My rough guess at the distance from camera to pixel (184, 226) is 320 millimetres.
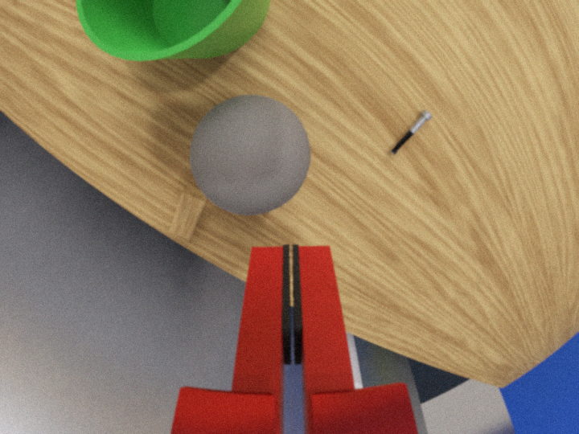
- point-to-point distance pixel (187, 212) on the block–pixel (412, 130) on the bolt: 167 millimetres
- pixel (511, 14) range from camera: 110 millimetres
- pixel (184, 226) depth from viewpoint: 192 millimetres
